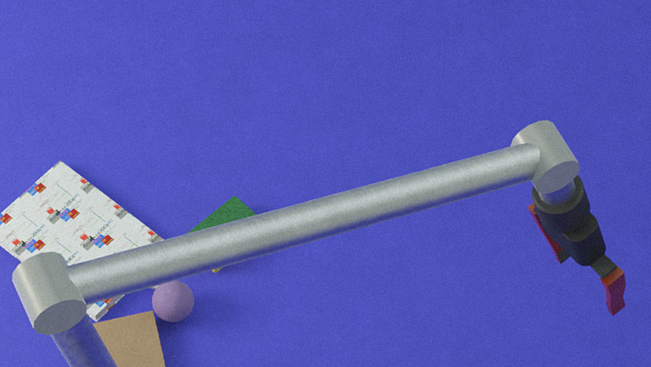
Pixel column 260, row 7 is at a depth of 10.2 ft.
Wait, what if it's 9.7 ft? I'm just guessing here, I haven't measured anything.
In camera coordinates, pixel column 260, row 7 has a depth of 10.2 ft.
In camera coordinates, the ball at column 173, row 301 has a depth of 9.1 ft.
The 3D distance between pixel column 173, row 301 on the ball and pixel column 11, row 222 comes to 0.9 ft.
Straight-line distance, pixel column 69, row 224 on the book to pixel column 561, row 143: 3.1 ft.
